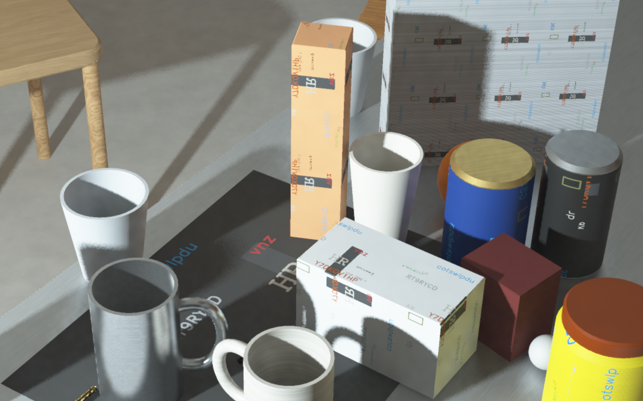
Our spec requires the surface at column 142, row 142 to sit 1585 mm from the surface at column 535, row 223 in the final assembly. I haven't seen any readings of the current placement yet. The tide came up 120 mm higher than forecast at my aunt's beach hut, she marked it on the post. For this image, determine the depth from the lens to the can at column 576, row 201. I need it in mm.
approx. 1080 mm

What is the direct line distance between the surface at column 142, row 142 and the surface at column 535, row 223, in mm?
approx. 1719 mm

